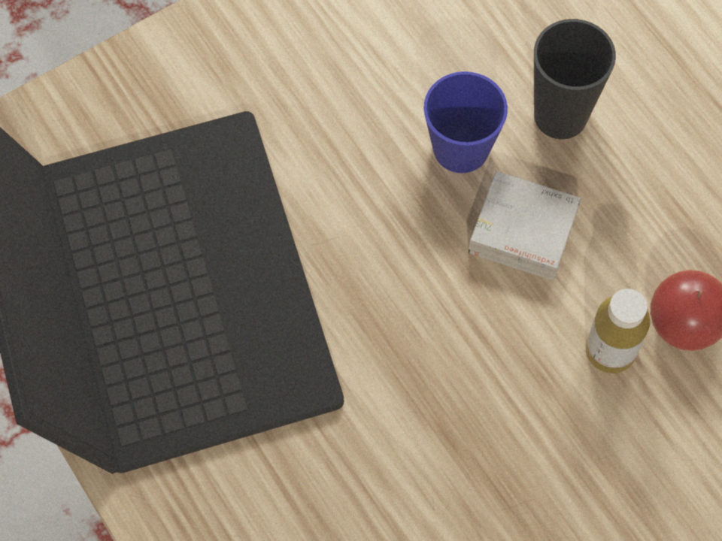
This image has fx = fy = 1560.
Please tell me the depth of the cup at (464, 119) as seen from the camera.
1.45 meters
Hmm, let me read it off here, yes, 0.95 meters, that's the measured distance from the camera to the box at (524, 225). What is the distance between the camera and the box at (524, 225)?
0.95 meters
